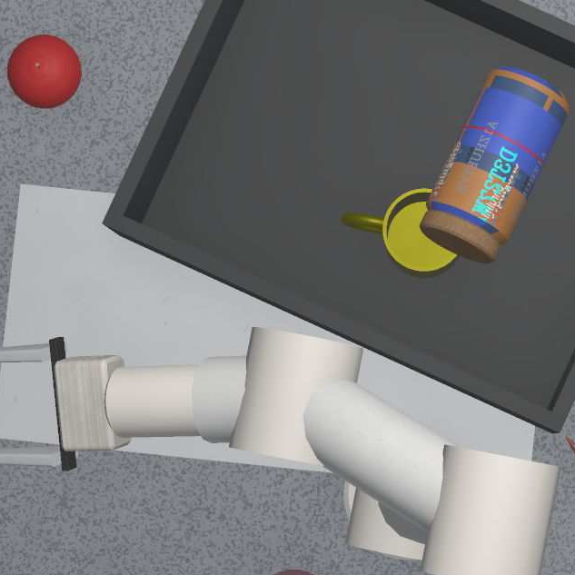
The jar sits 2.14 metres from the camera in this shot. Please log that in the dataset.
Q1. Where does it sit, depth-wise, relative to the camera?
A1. 2.14 metres

